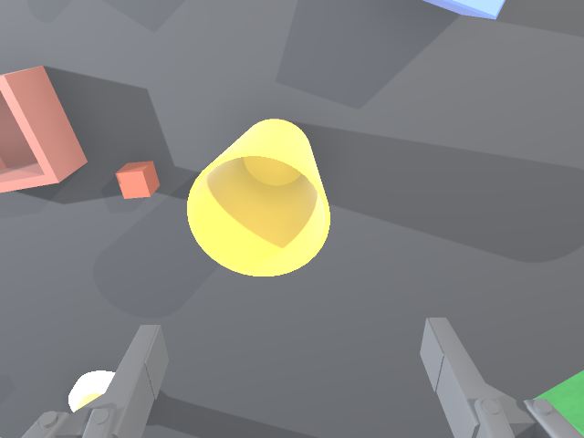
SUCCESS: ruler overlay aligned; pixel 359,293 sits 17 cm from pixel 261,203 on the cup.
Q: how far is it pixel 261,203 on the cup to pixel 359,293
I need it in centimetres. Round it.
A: 17 cm
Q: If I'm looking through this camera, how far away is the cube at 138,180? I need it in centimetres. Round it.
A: 37 cm from the camera.
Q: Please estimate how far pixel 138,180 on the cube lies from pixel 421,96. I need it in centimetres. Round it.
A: It comes to 26 cm.
